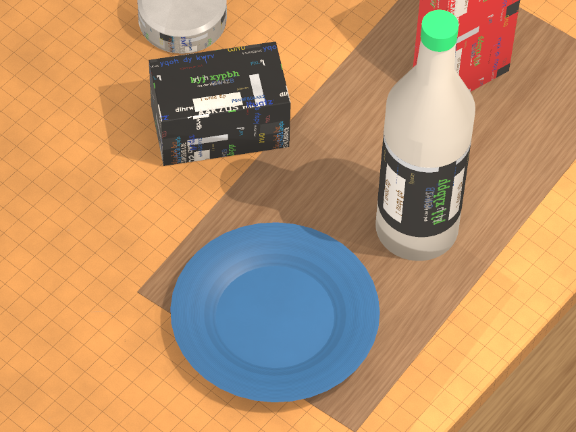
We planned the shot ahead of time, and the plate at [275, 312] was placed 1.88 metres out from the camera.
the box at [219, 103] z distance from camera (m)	1.91
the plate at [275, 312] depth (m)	1.88
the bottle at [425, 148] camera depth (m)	1.78
